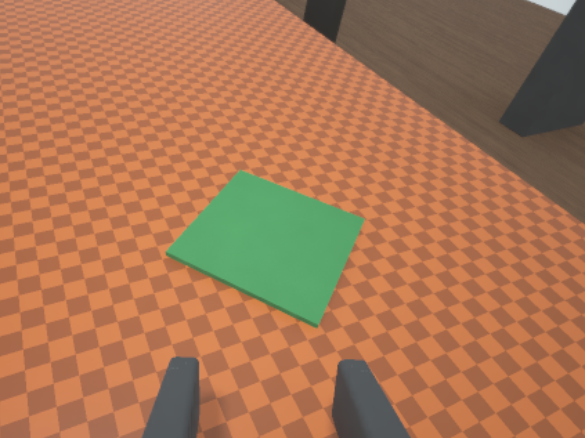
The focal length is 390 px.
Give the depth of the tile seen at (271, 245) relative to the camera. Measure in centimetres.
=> Roughly 19.2 centimetres.
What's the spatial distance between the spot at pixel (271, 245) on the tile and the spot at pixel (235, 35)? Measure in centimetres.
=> Roughly 27.9 centimetres.
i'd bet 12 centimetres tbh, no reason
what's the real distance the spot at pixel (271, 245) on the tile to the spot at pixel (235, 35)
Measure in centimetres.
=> Roughly 27.9 centimetres.
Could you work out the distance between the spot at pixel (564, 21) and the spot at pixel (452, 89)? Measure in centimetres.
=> Roughly 62.4 centimetres.
